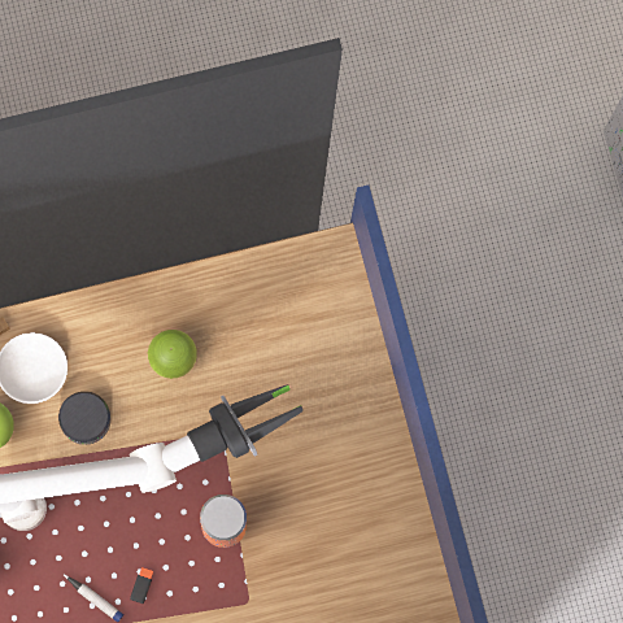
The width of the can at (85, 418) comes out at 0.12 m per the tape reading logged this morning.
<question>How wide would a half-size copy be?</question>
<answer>0.06 m</answer>
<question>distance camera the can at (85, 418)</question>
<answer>4.72 m</answer>
